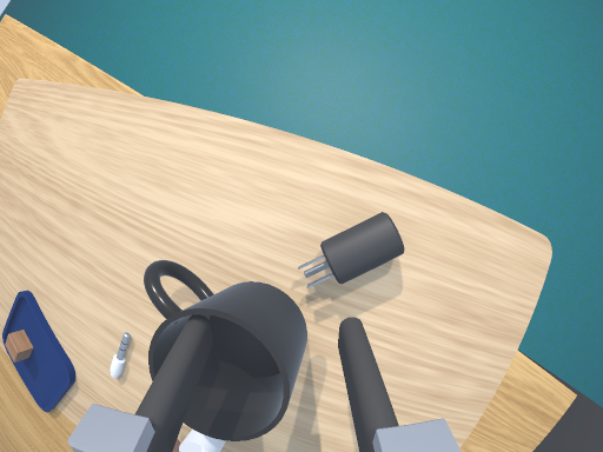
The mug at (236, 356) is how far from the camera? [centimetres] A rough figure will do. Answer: 20 centimeters
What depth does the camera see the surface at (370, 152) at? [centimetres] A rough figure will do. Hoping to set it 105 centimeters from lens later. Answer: 107 centimeters
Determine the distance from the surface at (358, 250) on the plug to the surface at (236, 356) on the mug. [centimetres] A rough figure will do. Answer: 12 centimeters
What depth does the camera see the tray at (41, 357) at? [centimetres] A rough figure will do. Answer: 23 centimeters
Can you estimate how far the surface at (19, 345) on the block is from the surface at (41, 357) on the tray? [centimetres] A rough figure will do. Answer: 3 centimeters
